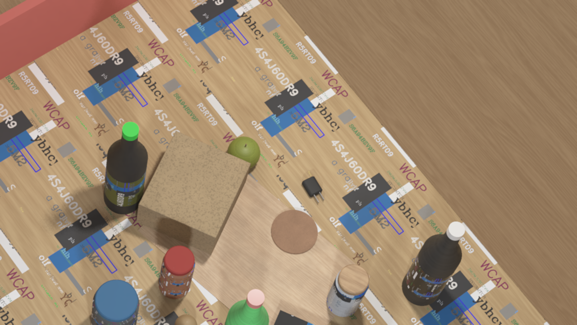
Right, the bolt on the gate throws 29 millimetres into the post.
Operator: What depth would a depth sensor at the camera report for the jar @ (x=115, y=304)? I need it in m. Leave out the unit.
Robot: 2.83
